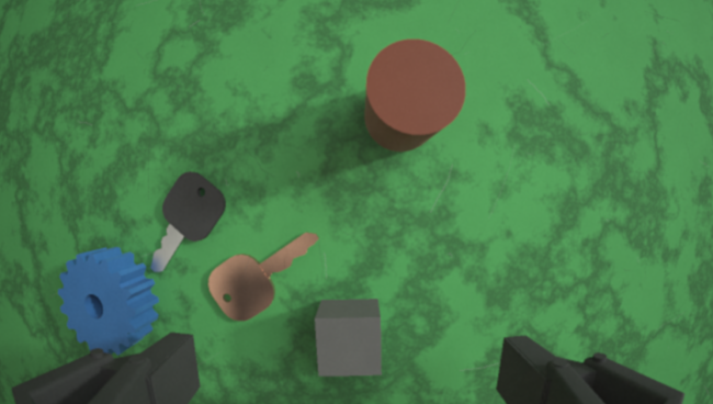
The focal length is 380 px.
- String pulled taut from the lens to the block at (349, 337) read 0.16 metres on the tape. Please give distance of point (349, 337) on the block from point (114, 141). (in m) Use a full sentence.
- From point (349, 337) on the block to point (114, 141) it is 0.171 metres.
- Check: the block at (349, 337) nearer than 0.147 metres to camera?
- no
